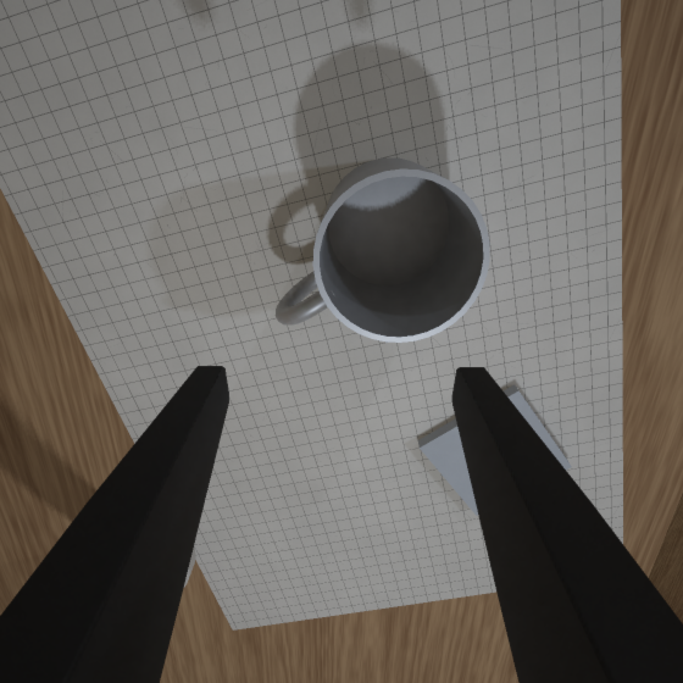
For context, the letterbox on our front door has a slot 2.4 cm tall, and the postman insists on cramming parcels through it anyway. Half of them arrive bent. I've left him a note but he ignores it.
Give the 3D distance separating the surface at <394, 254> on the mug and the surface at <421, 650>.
Between the surface at <394, 254> on the mug and the surface at <421, 650>, the distance is 40.8 cm.
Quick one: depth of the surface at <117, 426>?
The range from the camera to the surface at <117, 426> is 36.4 cm.
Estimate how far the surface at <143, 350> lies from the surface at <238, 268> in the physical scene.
The vector from the surface at <238, 268> to the surface at <143, 350> has a length of 9.6 cm.
